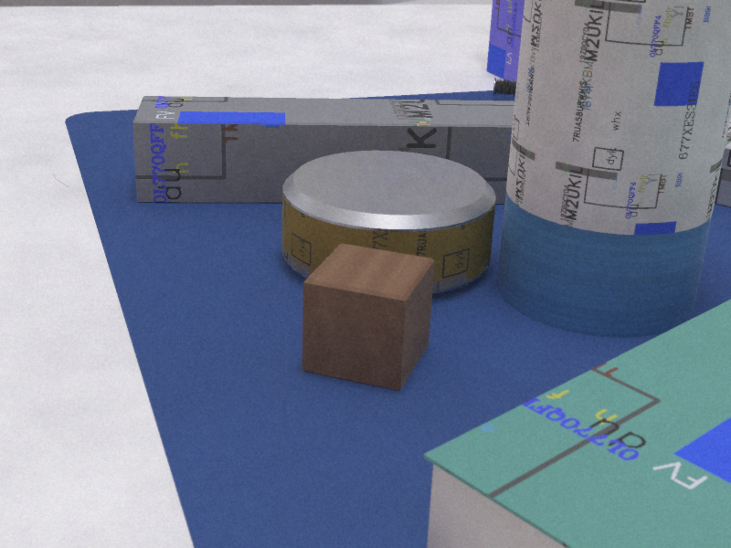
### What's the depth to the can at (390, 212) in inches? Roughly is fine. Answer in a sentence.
The distance from the camera to the can at (390, 212) is 15 inches.

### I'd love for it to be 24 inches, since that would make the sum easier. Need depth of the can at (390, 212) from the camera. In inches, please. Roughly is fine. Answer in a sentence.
Seen from the camera, the can at (390, 212) lies at a depth of 15 inches.

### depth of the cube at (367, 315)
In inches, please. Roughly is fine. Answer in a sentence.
The distance between the lens and the cube at (367, 315) is 13 inches.

